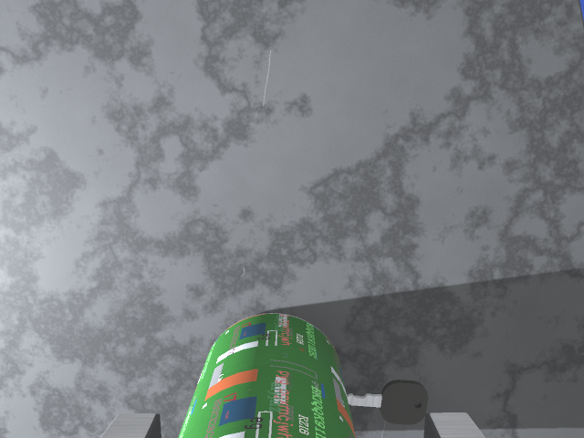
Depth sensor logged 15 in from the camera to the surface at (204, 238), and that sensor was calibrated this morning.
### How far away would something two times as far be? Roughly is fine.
30 in

